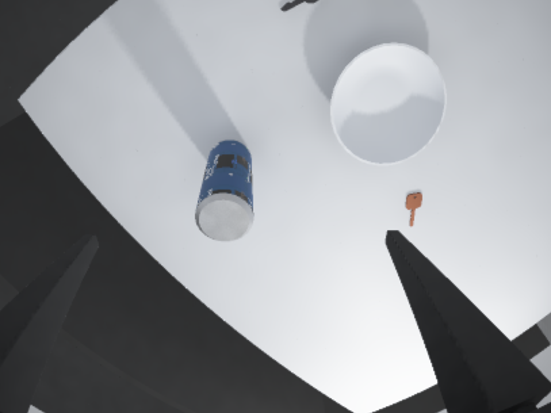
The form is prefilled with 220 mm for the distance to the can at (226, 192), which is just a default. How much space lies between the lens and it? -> Its depth is about 289 mm.
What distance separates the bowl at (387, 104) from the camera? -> The bowl at (387, 104) sits about 383 mm away.
